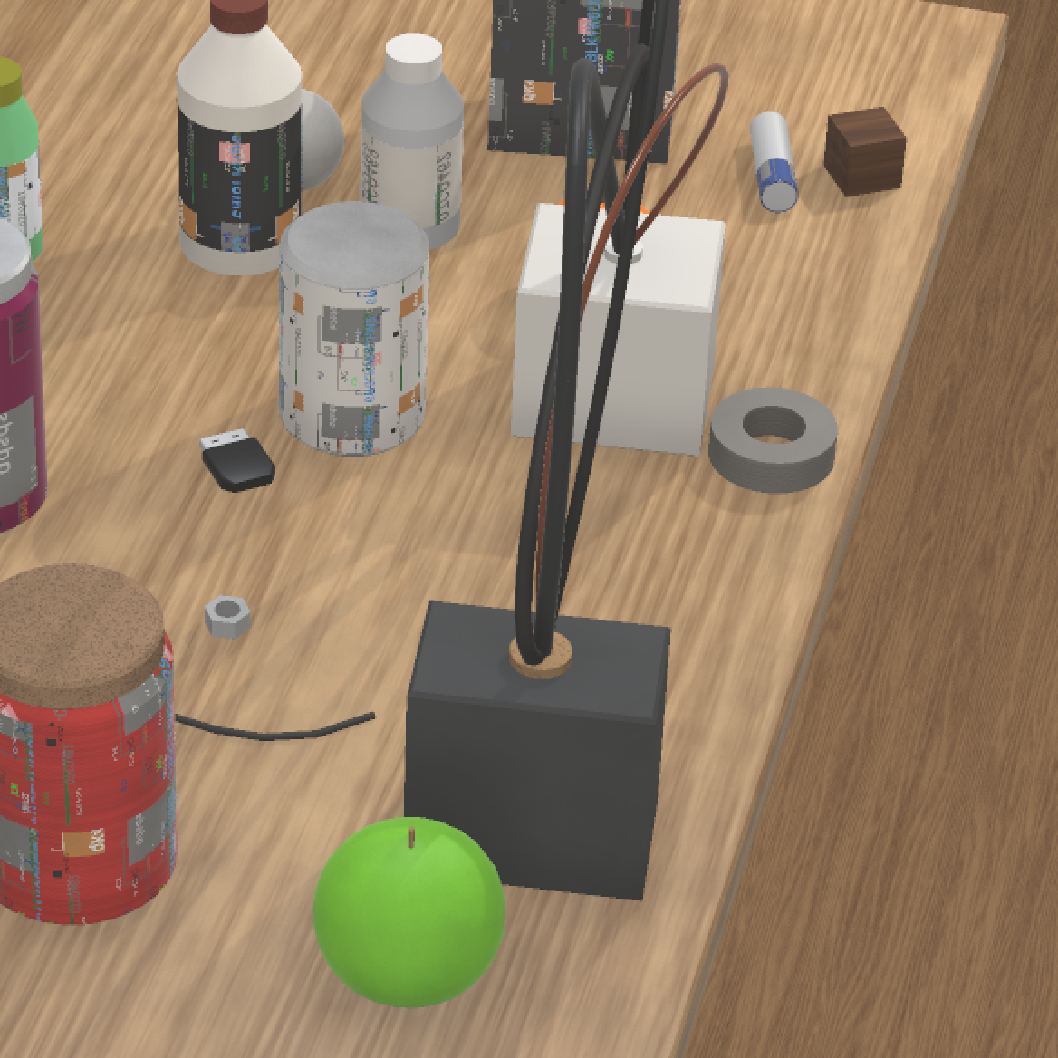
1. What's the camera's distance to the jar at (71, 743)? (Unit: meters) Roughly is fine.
The camera is 1.7 m from the jar at (71, 743).
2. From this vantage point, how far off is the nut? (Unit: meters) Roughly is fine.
Approximately 1.9 m.
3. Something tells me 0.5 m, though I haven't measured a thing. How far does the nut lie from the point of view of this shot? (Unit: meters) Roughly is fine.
It's roughly 1.9 m from the lens.
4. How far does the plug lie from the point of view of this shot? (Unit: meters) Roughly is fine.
2 m or so.
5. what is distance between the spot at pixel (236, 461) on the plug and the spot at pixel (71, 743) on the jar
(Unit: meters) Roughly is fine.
Around 0.3 m.
